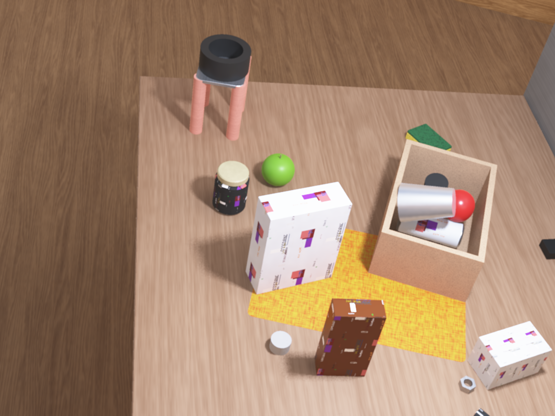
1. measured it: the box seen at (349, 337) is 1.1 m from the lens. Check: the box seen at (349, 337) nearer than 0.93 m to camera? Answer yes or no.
no
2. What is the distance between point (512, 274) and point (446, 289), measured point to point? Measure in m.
0.14 m
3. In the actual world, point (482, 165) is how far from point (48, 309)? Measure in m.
0.99 m
